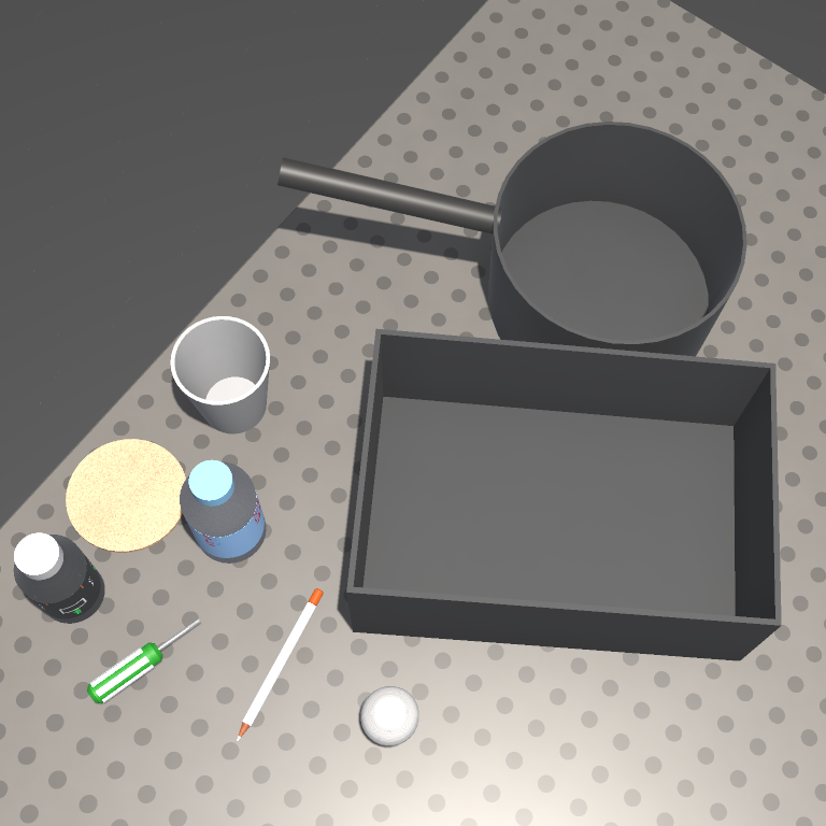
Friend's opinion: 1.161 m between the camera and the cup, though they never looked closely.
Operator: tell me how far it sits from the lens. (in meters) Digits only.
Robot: 1.045
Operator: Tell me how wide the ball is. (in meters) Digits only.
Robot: 0.042
